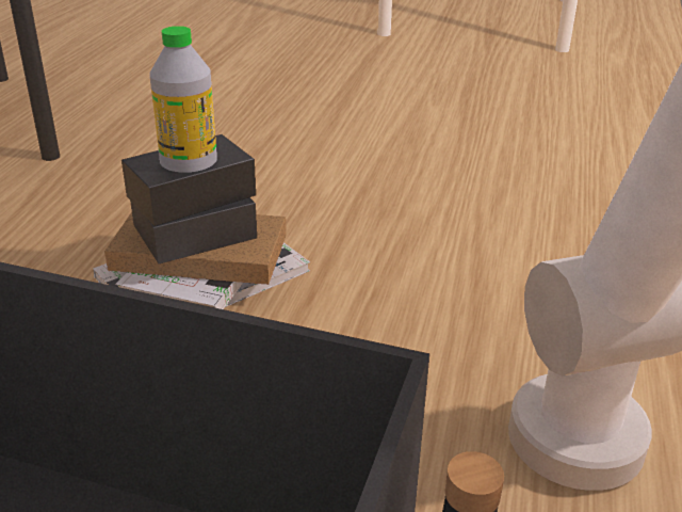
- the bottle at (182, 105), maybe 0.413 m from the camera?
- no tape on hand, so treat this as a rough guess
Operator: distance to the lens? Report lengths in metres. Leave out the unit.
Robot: 0.845
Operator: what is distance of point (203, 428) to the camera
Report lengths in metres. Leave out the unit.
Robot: 0.633
